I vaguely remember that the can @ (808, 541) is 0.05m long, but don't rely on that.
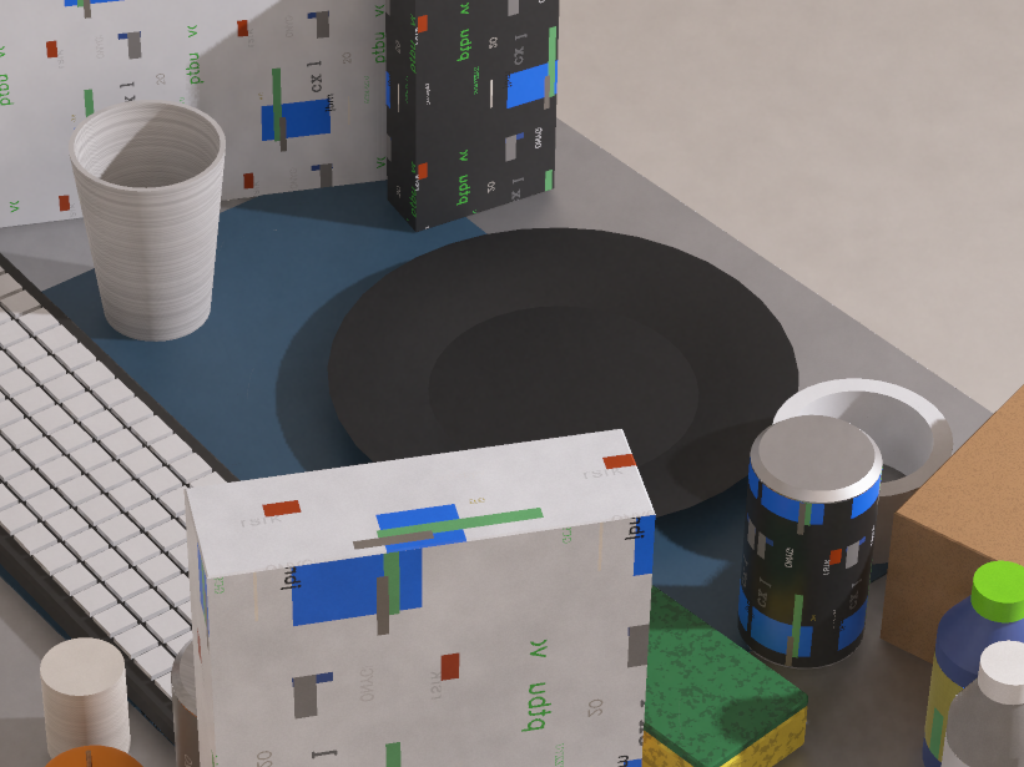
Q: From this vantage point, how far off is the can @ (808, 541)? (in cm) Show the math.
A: True size ≈ 13.3 cm
Edges: (794, 668), (821, 415)
Apparent size = √((821 - 794)² + (668 - 415)²) = 254 px
Focal length ≈ 3660 px
Depth = focal length × true size / apparent size = 3660 × 13.3 / 254 = 191.6 cm
